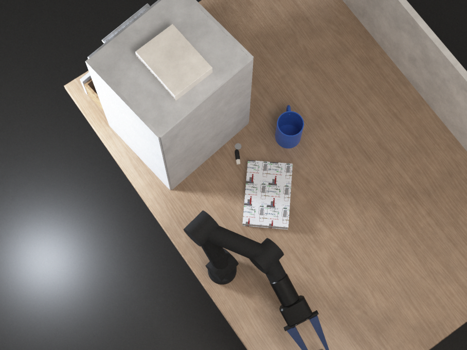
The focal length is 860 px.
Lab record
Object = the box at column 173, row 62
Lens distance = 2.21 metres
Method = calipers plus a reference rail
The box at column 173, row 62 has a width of 0.17 metres.
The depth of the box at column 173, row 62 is 2.21 metres.
